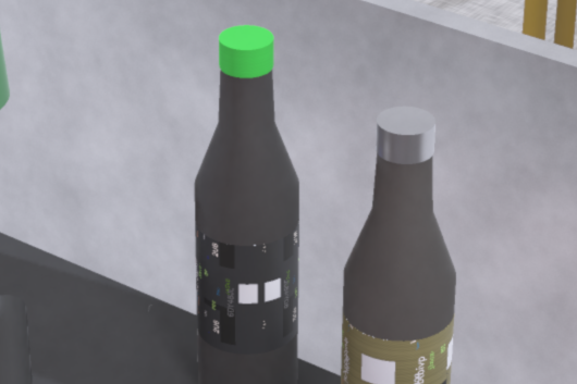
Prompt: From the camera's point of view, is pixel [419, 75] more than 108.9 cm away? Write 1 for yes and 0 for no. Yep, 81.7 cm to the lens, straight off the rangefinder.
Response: 0

